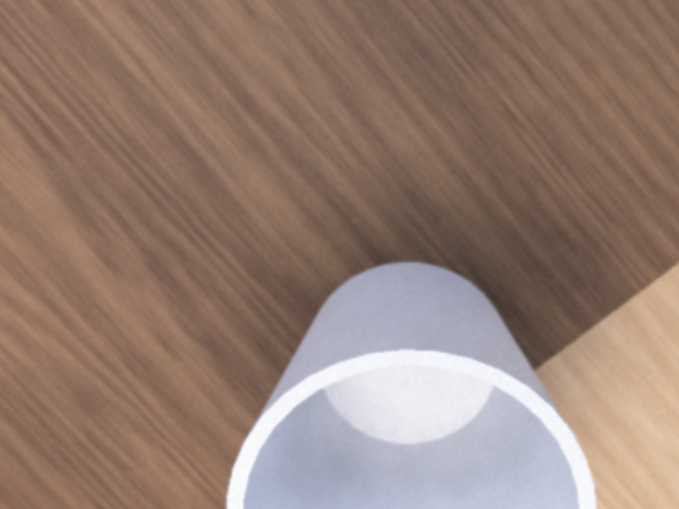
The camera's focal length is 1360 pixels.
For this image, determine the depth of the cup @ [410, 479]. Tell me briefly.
It's roughly 328 millimeters from the lens.
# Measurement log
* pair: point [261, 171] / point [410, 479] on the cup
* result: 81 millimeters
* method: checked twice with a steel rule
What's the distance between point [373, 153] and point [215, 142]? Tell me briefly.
I get 37 millimeters.
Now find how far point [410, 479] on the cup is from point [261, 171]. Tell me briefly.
81 millimeters
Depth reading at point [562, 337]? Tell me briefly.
330 millimeters.
